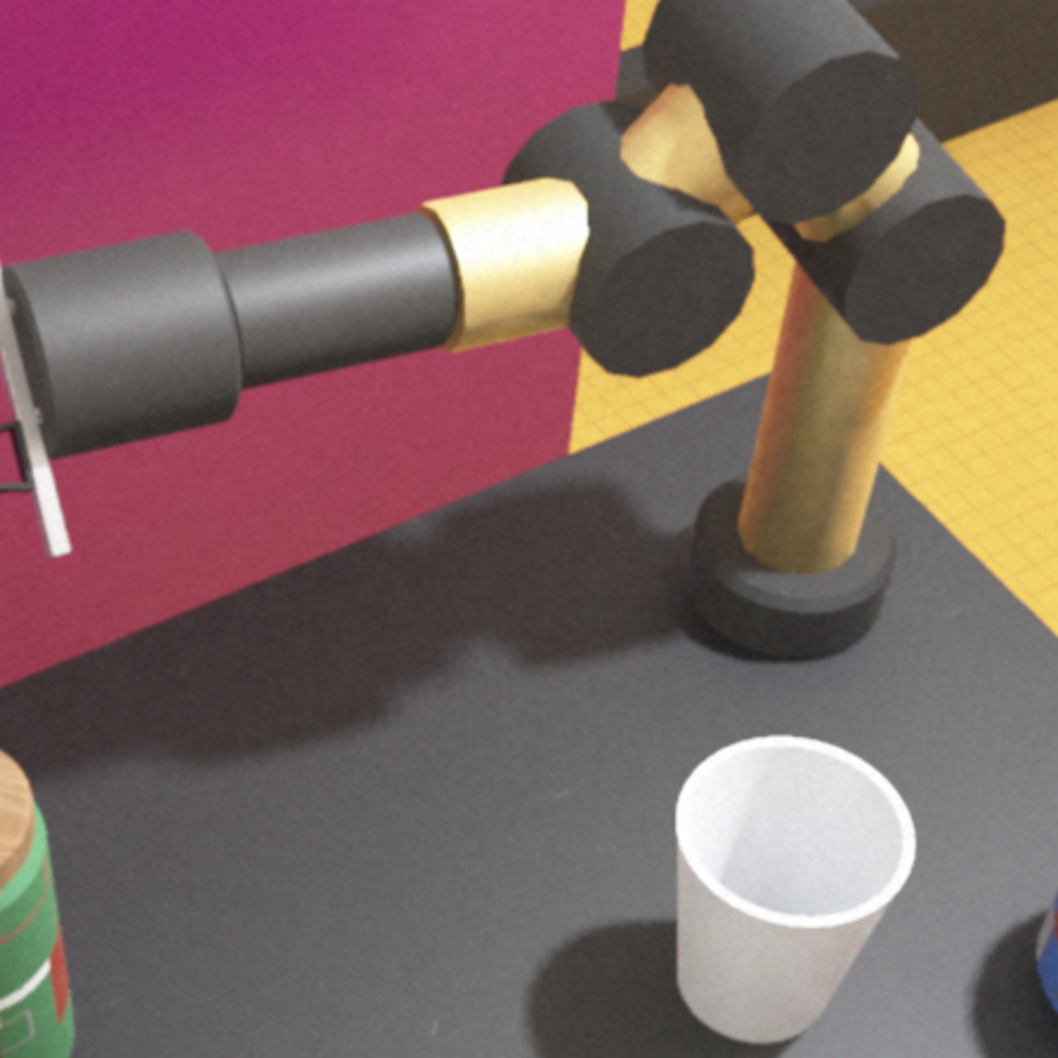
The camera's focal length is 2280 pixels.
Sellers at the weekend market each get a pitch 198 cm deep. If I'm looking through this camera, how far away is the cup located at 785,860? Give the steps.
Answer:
Real span ~ 7.5 cm
Edge pixels: (678, 890), (896, 890)
Span in pixels = 896 - 678 = 218 px
Depth = focal length * real span / span in pixels = 2280 * 7.5 / 218 = 78.4 cm
